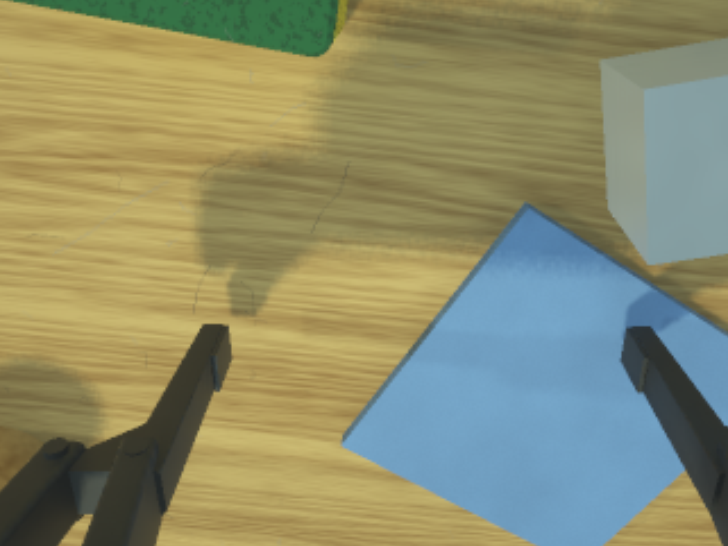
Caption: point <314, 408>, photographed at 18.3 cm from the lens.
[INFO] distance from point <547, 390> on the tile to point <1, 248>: 13.6 cm.
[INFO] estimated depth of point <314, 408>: 18.3 cm.
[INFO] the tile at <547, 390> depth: 17.1 cm.
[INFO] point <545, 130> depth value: 14.6 cm.
